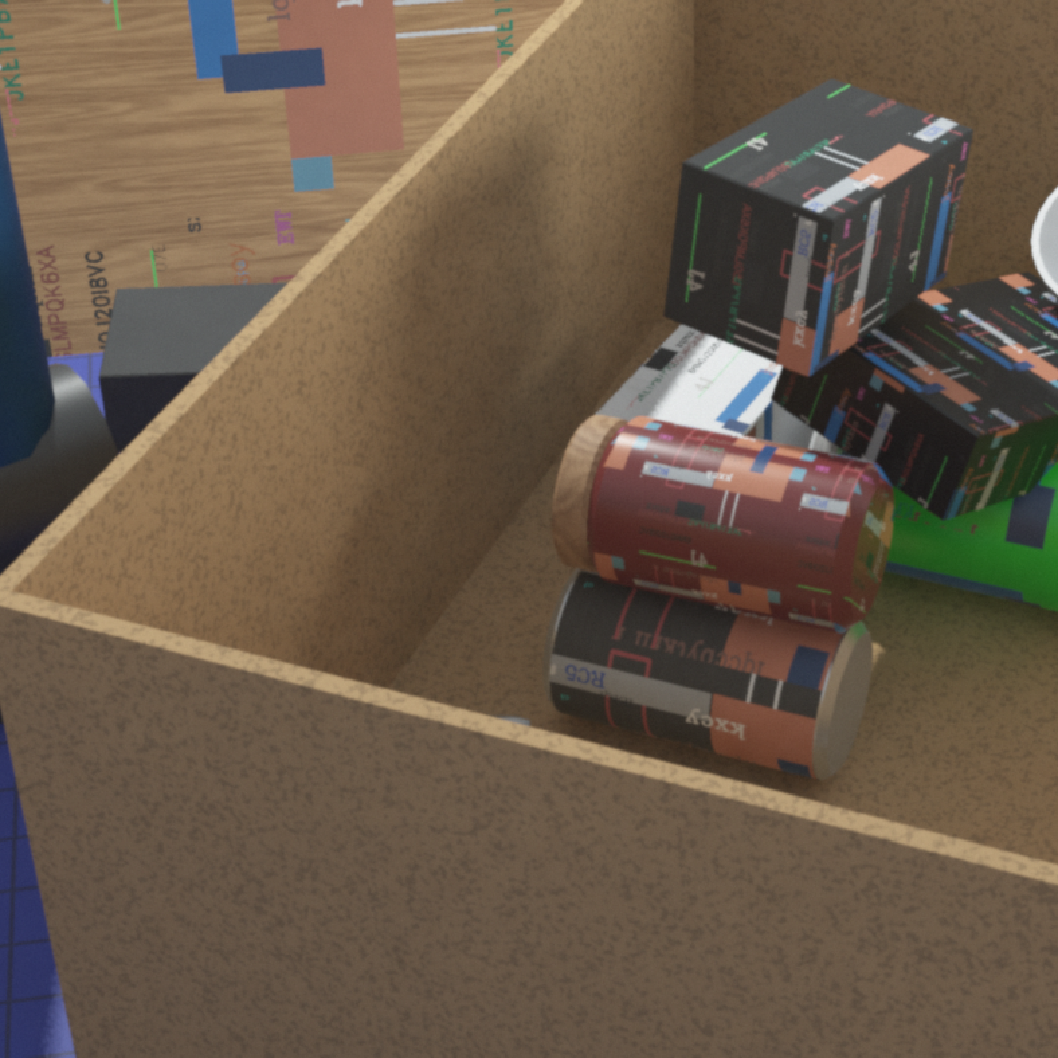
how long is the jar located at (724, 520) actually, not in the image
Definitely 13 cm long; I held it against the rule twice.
13 cm.

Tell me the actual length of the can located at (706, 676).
Approximately 12.8 cm.

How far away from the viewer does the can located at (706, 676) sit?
Approximately 96.3 cm.

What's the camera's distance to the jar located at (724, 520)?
Approximately 93.2 cm.

